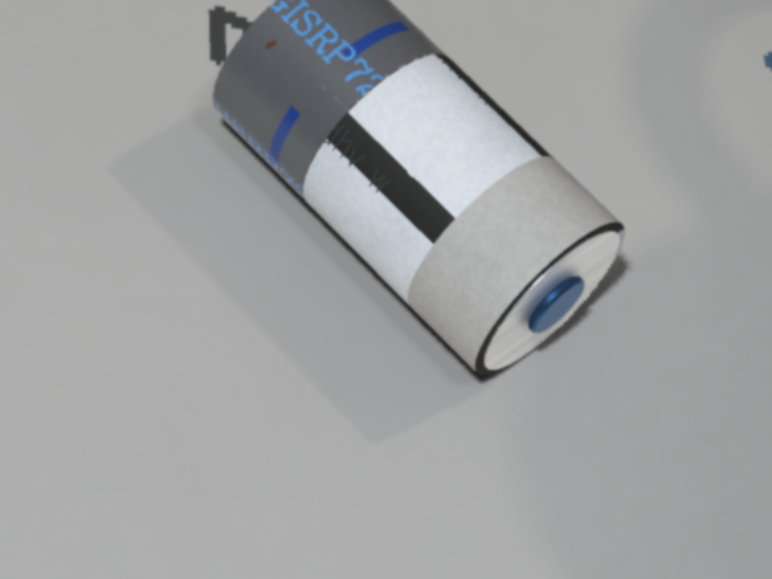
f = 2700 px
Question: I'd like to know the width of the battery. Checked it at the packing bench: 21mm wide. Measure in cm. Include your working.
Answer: True span ≈ 2.1 cm (as stated)
So the width is 2.1 cm.
